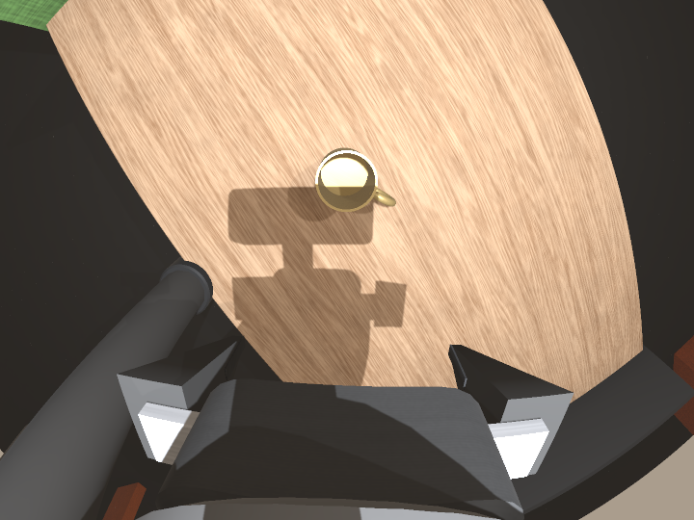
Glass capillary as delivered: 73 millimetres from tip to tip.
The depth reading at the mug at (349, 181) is 491 millimetres.
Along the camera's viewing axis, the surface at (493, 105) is 461 millimetres out.
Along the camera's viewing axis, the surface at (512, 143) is 481 millimetres out.
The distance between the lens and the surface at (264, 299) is 552 millimetres.
